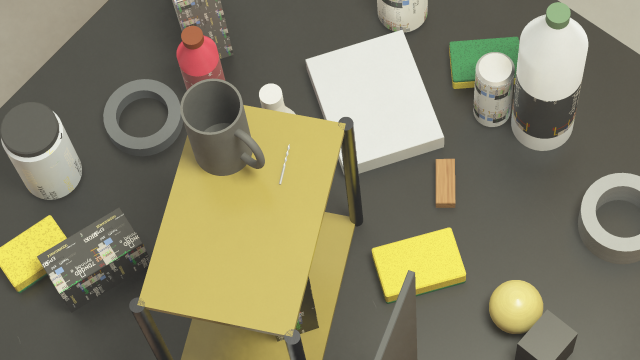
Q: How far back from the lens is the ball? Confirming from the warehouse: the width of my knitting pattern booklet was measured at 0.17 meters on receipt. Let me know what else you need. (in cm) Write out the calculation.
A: Actual size ≈ 7.1 cm
Edges: (496, 325), (534, 287)
Apparent size = √((534 − 496)² + (325 − 287)²) = 54 px
Focal length ≈ 1560 px
Depth = focal length × actual size / apparent size = 1560 × 7.1 / 54 = 205.1 cm
